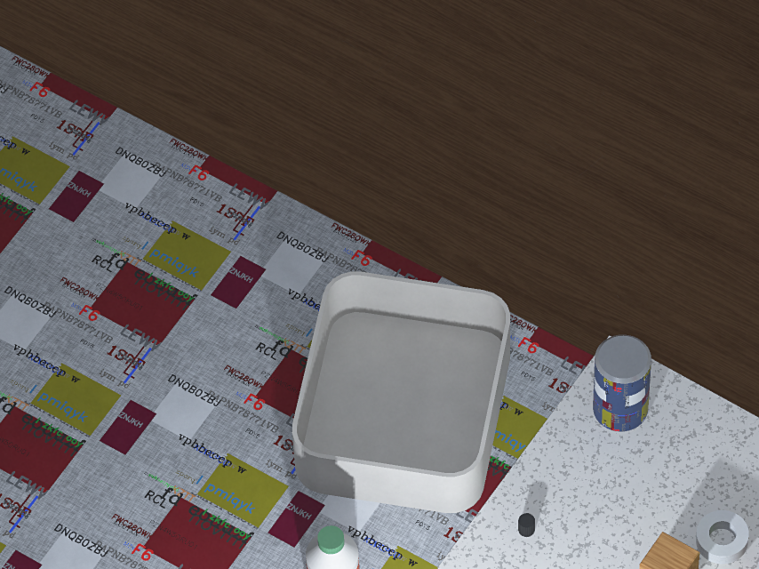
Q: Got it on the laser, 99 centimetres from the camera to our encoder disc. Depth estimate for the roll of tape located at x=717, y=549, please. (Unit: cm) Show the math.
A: Physical size ≈ 6.0 cm
Edge pixels: (696, 536), (747, 536)
Size in the image = 747 - 696 = 51 px
Focal length ≈ 4060 px
Depth = focal length · physical size / size in the image = 4060 · 6.0 / 51 = 477.6 cm
